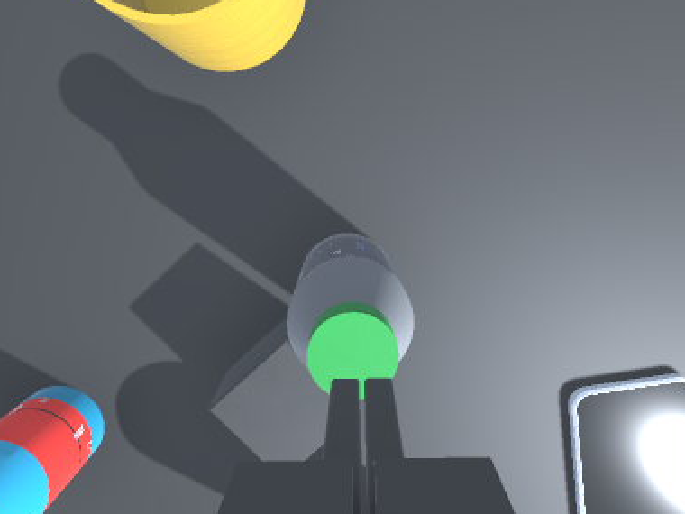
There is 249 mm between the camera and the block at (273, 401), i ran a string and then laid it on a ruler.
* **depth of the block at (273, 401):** 249 mm.
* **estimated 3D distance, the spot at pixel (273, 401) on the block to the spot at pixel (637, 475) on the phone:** 216 mm.
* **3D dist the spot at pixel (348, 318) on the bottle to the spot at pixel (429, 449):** 171 mm.
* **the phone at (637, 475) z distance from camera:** 303 mm.
